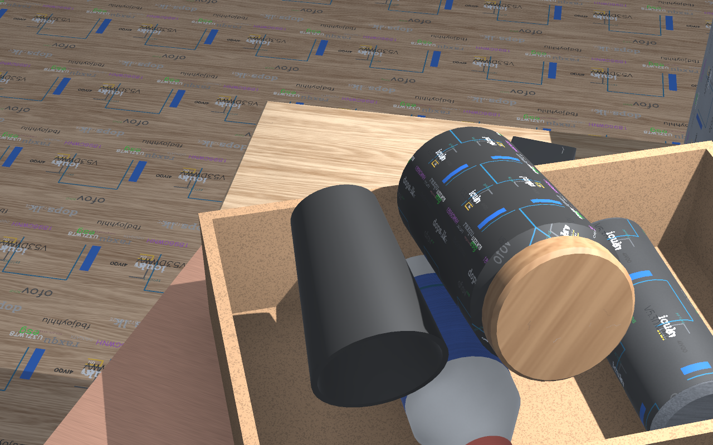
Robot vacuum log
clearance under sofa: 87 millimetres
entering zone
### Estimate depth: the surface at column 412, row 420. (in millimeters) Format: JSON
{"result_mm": 551}

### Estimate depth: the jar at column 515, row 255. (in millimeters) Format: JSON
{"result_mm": 482}

